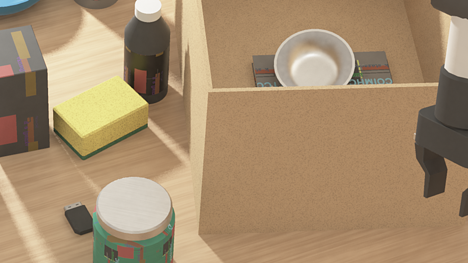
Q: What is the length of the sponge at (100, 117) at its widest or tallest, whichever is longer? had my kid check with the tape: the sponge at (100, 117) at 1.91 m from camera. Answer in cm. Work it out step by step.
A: Distance = 191.0 cm (from the question)
Opposite edges: (60, 138), (140, 96)
Apparent size = √((140 - 60)² + (138 - 96)²) = 90 px
Focal length ≈ 1650 px
True size = distance × apparent size / focal length = 191.0 × 90 / 1650 = 10.4 cm
